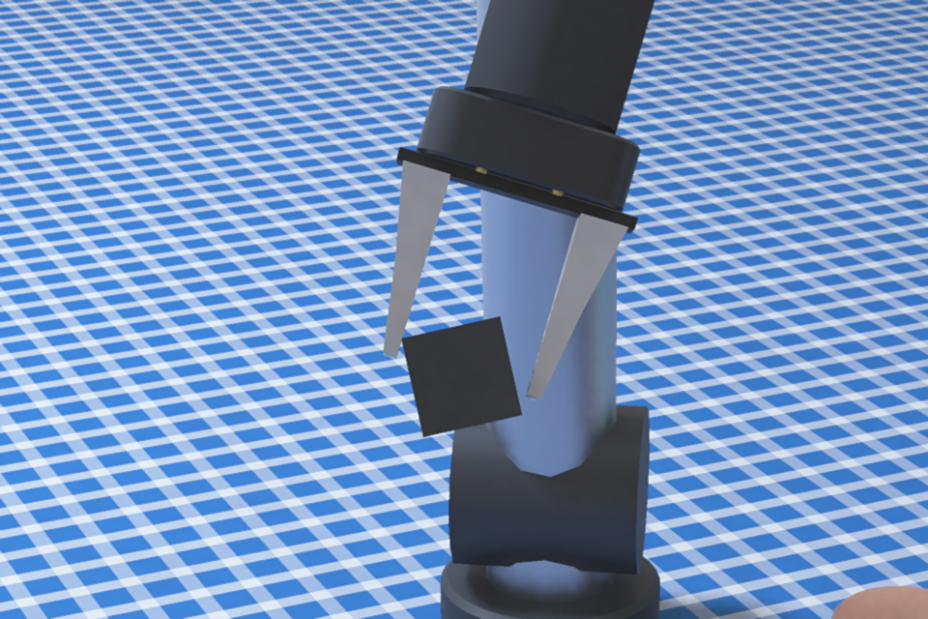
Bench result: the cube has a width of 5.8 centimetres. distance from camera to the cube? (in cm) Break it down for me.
Actual span = 5.8 cm (from the question)
Opposite edges: (411, 387), (511, 365)
Span in the image = √((511 − 411)² + (387 − 365)²) = 102 px
Focal length ≈ 2730 px
Distance from the camera = focal length × actual span ÷ span in the image = 2730 × 5.8 ÷ 102 = 155.2 cm
